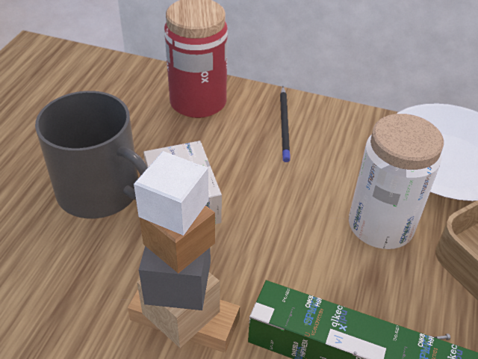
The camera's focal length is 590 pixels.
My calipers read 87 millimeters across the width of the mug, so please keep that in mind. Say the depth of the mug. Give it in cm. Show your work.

True span ≈ 8.7 cm (given)
Edge pixels: (47, 167), (133, 141)
Span in the image = √((133 - 47)² + (167 - 141)²) = 90 px
Distance from the camera = focal length · true span / span in the image = 590 · 8.7 / 90 = 57.0 cm
